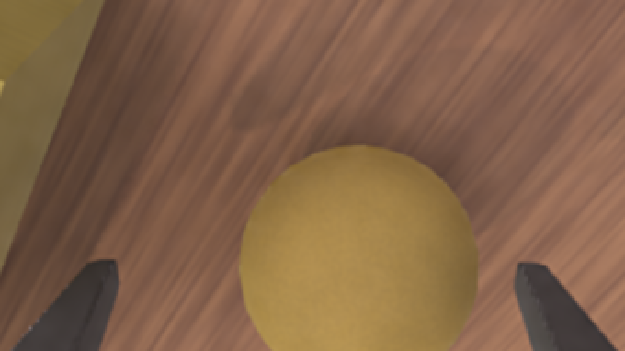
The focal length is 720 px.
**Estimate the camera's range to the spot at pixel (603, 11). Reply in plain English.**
Depth: 11.8 cm.

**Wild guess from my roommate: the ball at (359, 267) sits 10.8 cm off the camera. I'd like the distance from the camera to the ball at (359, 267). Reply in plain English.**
Somewhere near 10.2 cm.

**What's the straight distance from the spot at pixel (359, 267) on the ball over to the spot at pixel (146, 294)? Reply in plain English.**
About 6.7 cm apart.

